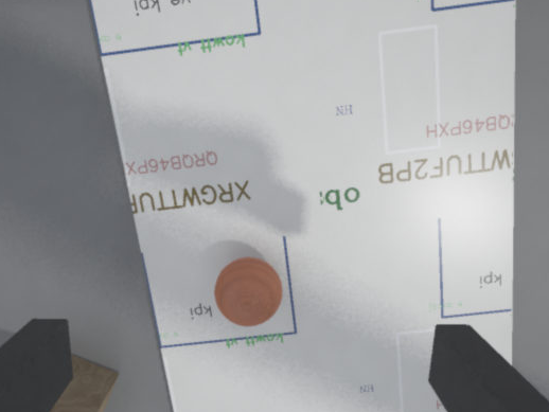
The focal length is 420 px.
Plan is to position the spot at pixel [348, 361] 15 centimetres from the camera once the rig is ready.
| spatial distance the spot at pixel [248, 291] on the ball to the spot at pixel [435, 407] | 12.1 centimetres. |
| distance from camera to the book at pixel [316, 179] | 18.5 centimetres. |
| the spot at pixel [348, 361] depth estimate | 20.6 centimetres. |
